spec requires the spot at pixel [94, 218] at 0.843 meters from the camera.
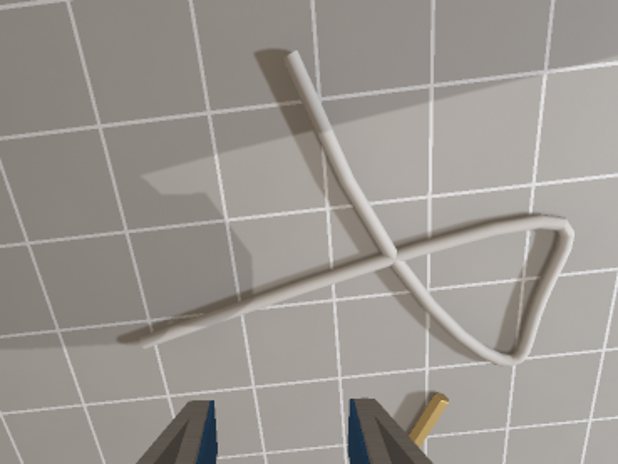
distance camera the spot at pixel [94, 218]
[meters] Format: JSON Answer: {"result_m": 0.191}
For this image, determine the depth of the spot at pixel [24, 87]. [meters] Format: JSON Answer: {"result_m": 0.176}
